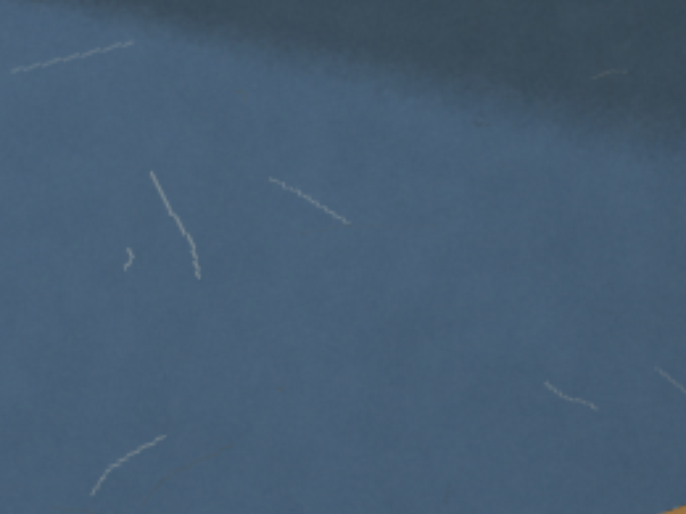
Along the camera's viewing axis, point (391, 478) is 44.3 centimeters out.
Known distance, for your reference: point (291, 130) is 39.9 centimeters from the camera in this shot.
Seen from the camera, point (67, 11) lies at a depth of 38.4 centimeters.
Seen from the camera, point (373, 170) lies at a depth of 40.4 centimeters.
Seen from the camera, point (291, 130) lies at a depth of 39.9 centimeters.
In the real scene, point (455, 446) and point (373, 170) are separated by 8.4 centimeters, point to point.
